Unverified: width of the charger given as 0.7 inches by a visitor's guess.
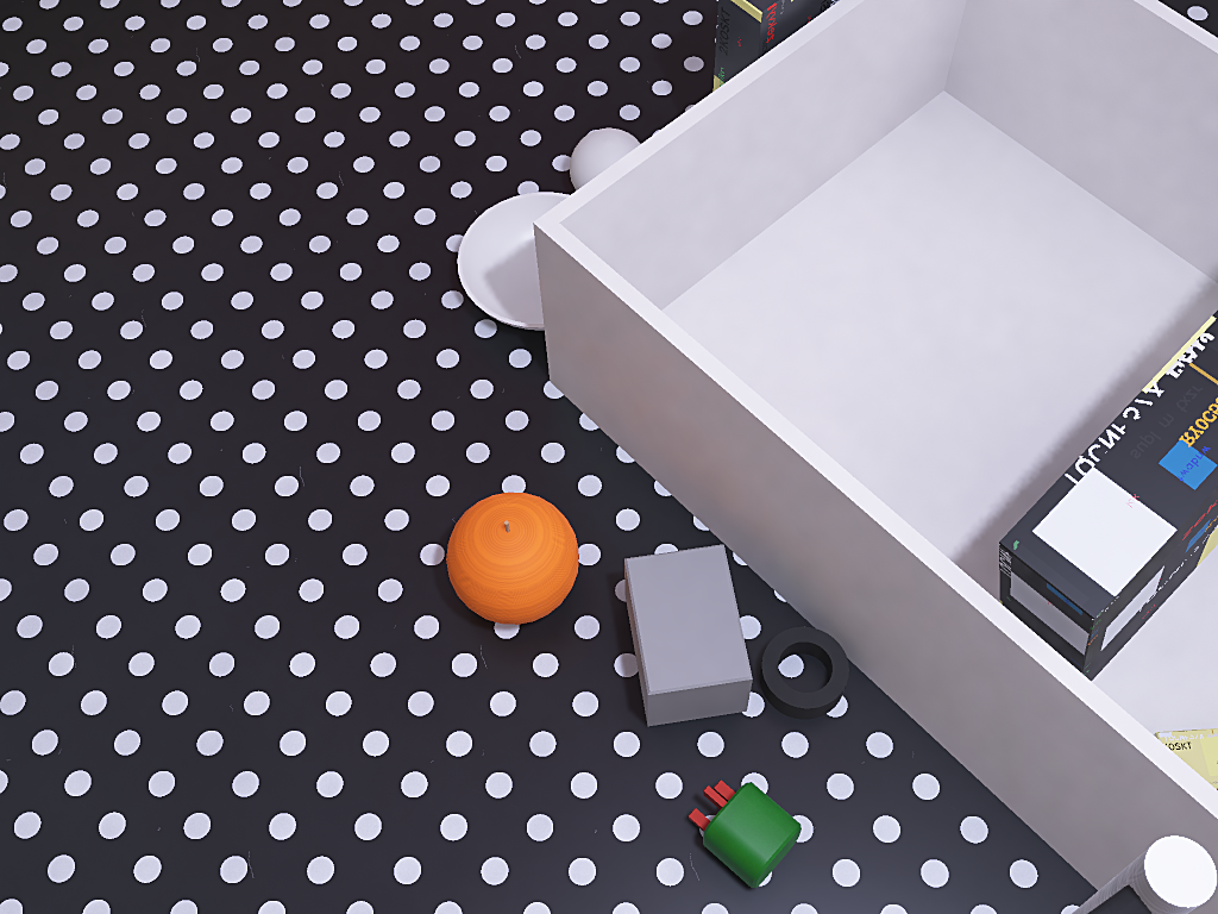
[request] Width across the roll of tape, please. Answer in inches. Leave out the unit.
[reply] 2
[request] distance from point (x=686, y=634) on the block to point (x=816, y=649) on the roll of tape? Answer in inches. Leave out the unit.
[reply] 3.5
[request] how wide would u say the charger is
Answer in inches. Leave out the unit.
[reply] 2.2
